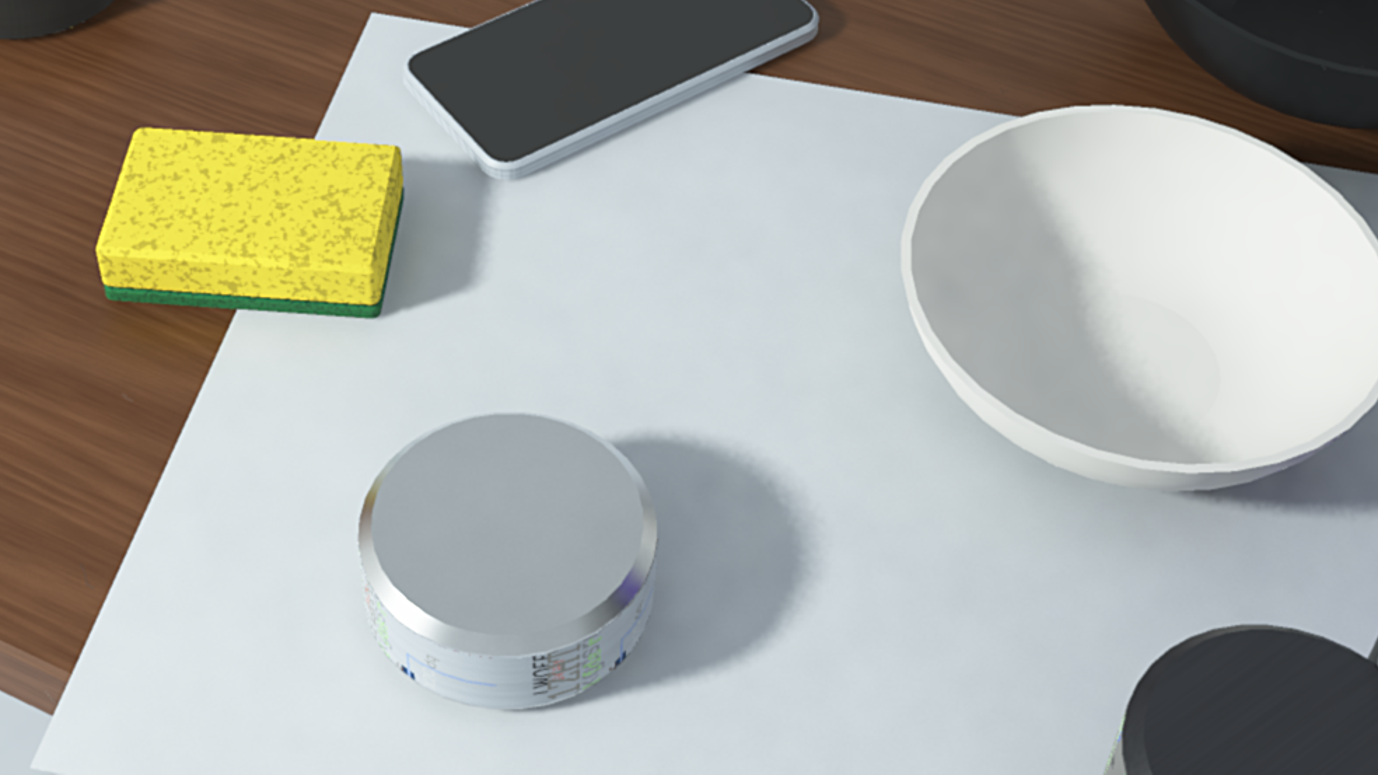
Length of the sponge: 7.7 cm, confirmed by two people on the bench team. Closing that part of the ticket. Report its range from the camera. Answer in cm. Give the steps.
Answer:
Real span = 7.7 cm (given)
Edges: (108, 212), (397, 233)
Span in pixels = √((397 - 108)² + (233 - 212)²) = 290 px
Focal length ≈ 2220 px
Depth = focal length · real span / span in pixels = 2220 · 7.7 / 290 = 58.9 cm
